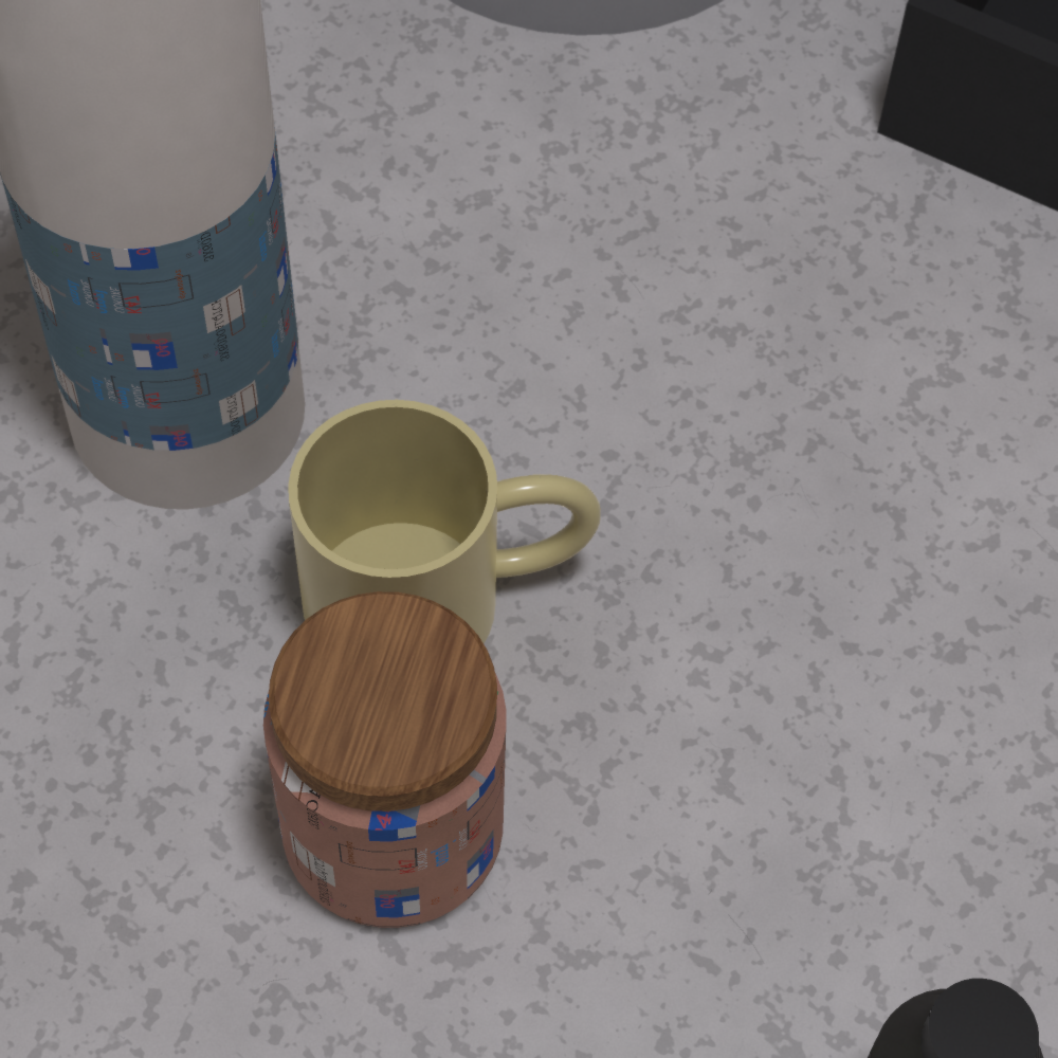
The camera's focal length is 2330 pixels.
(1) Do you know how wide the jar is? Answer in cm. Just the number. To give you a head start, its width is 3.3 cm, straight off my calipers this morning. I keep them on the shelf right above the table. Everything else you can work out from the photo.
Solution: 3.3
